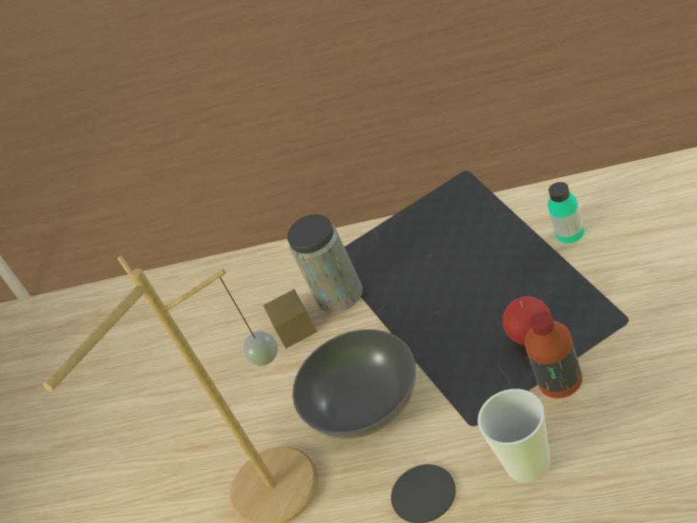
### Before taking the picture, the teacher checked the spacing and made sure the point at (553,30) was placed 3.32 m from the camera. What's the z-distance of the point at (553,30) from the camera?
3.32 m

